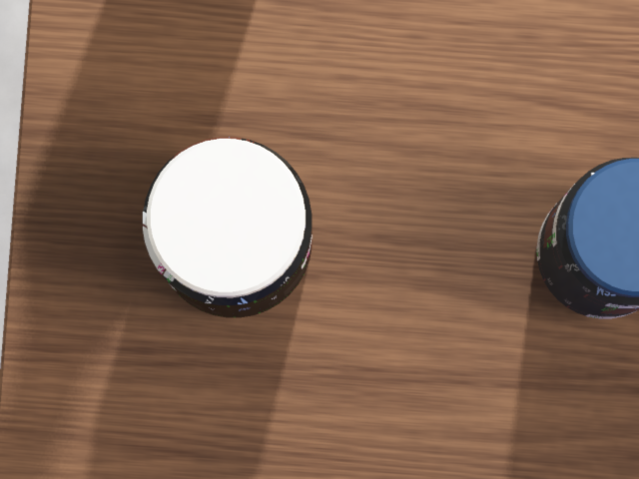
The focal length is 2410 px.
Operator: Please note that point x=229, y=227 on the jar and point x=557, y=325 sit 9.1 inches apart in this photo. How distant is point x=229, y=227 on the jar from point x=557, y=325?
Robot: 9.1 inches.
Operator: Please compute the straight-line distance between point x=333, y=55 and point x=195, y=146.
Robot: 6.6 inches.
